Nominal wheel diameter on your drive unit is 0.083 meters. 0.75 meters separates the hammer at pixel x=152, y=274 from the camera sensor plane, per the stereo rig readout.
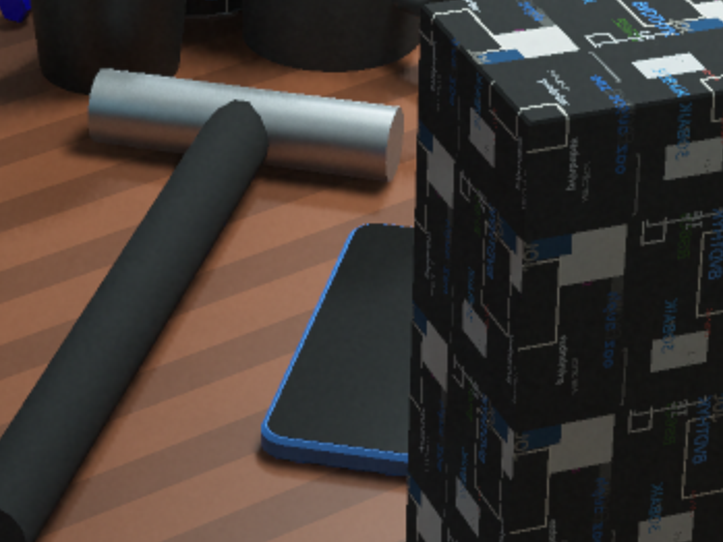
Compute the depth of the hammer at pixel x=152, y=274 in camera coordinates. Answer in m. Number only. 0.75
